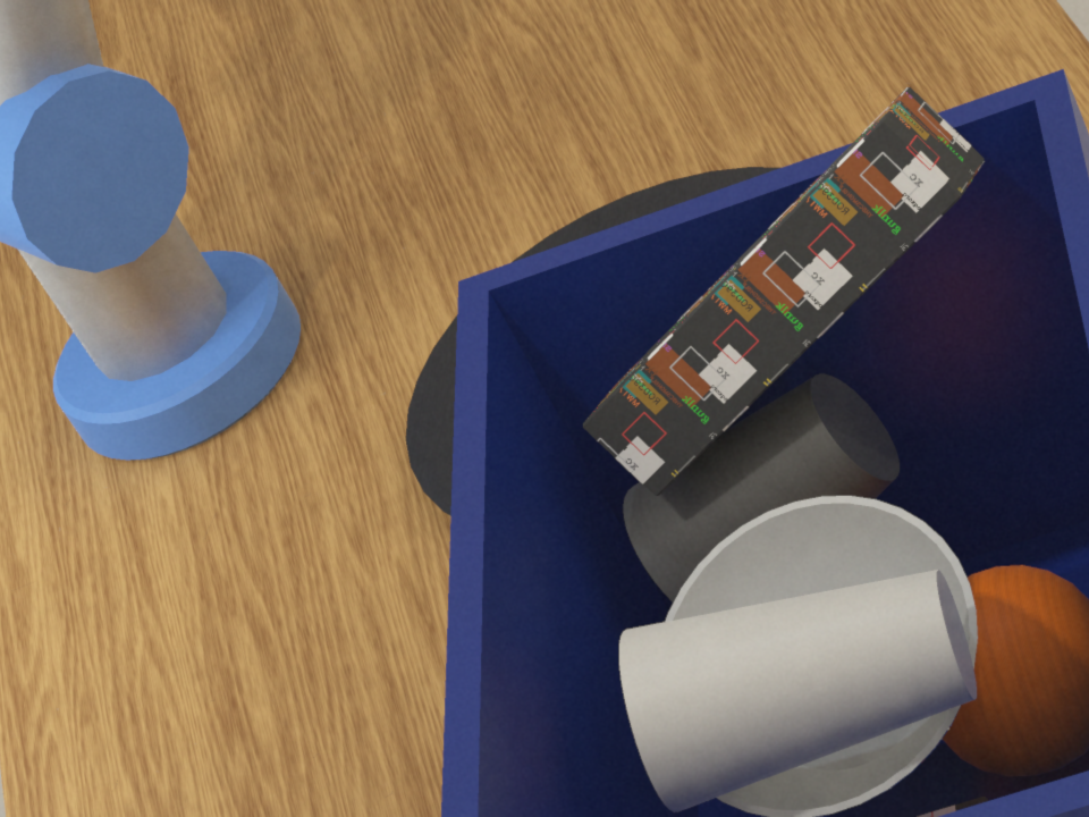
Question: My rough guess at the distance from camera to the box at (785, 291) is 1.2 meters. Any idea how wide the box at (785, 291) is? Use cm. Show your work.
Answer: Depth: about 121.5 cm
Endpoints: (744, 254), (824, 332)
Span in pixels = sqrt((824 - 744)^2 + (332 - 254)^2) = 112 px
Focal length: about 3190 px
True span = depth * span in pixels / focal length = 121.5 * 112 / 3190 = 4.3 cm
